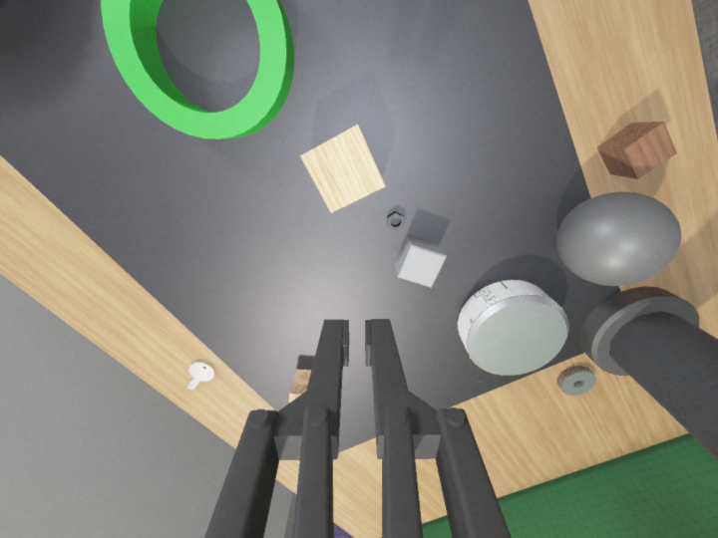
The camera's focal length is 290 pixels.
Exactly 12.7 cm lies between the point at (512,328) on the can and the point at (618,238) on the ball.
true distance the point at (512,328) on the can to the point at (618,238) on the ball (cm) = 12.7
